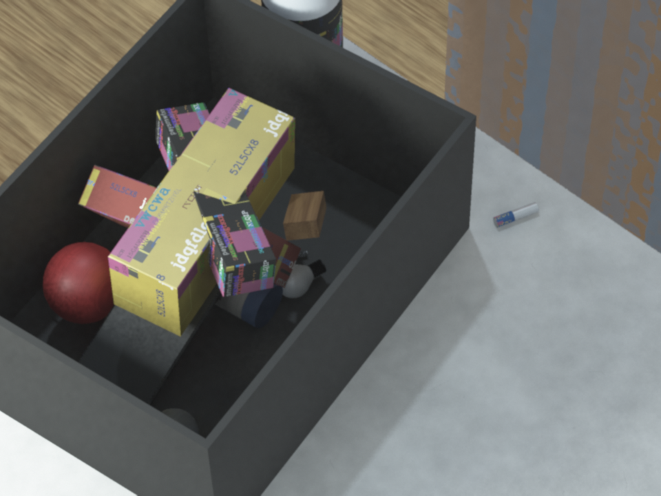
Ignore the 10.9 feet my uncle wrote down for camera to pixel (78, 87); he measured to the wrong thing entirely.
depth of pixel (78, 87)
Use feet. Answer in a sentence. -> The camera is 10.2 feet from pixel (78, 87).
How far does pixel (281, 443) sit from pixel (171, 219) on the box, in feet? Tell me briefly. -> Somewhere around 0.7 feet.
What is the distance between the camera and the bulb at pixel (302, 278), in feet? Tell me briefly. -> Roughly 6.2 feet.
